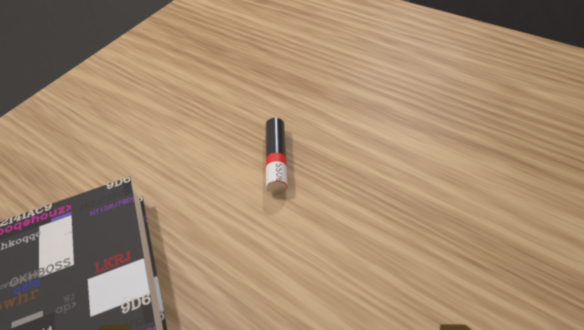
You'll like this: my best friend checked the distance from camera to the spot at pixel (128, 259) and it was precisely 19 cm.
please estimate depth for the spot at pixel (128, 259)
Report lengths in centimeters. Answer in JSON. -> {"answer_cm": 19}
